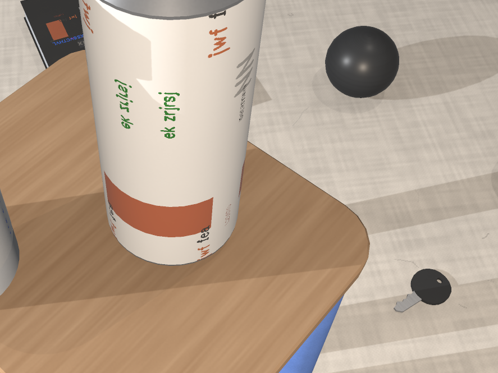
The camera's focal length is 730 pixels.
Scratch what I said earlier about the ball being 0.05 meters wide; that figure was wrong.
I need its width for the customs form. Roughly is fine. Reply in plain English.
Looks like 0.06 meters.
